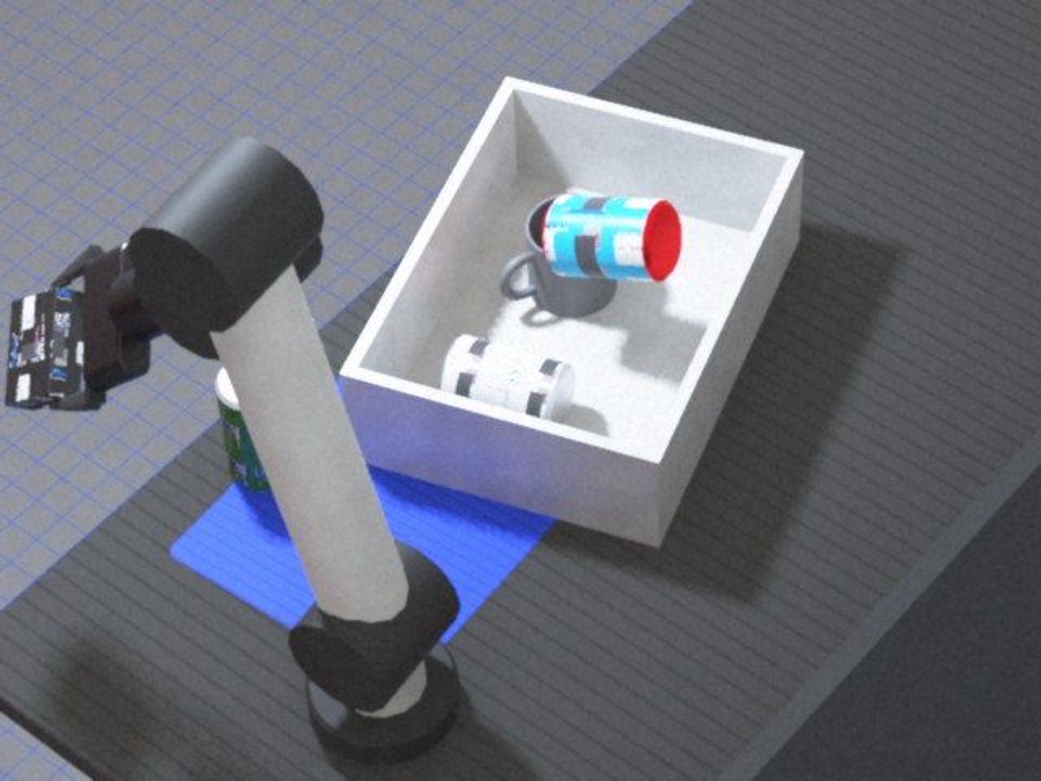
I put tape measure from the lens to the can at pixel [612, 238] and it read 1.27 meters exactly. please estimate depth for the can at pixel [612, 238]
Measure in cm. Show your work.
Distance from the camera ≈ 127.0 cm (given)
Answer: 127.0 cm
